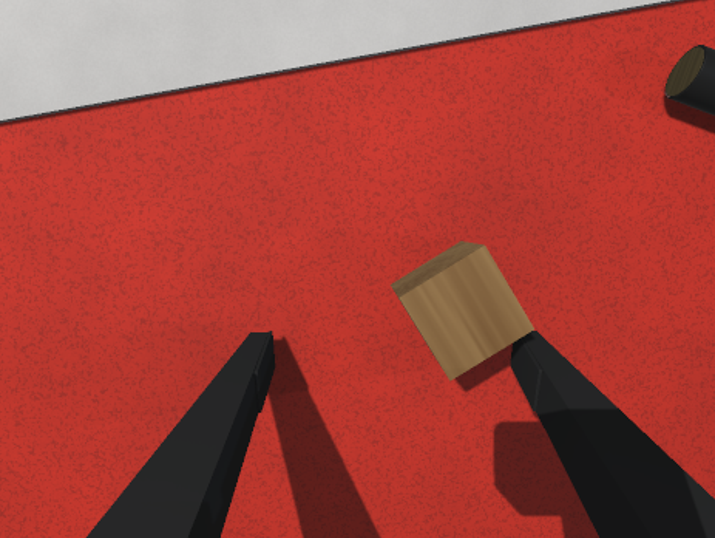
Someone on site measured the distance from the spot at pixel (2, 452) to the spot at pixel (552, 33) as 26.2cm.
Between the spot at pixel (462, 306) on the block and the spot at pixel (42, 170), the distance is 15.9cm.
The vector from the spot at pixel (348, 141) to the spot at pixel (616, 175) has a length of 10.4cm.
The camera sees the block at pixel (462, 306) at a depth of 15.1cm.
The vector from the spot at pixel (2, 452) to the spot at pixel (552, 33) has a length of 26.2cm.
